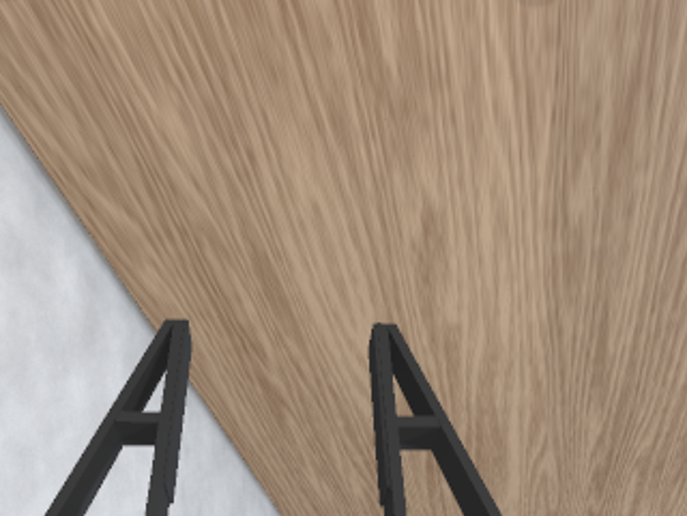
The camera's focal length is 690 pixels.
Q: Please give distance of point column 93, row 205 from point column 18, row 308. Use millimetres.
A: 124mm
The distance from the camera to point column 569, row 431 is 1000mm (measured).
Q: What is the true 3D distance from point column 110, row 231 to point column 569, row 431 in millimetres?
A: 694mm
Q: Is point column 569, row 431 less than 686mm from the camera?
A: Nope
